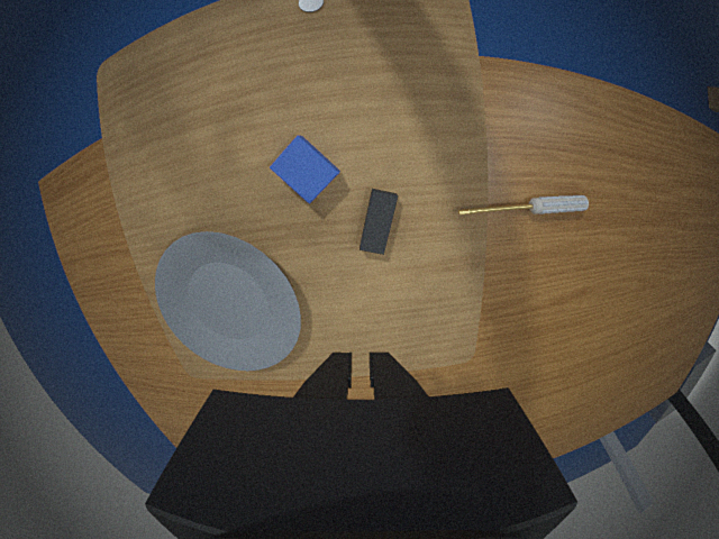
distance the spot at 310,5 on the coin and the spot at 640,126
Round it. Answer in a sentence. The Euclidean distance from the spot at 310,5 on the coin to the spot at 640,126 measures 39 centimeters.
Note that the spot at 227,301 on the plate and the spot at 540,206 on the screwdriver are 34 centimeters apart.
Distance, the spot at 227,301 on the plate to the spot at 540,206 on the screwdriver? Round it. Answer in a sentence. The spot at 227,301 on the plate and the spot at 540,206 on the screwdriver are 34 centimeters apart.
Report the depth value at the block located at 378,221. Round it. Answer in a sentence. The camera is separated from the block located at 378,221 by 25 centimeters.
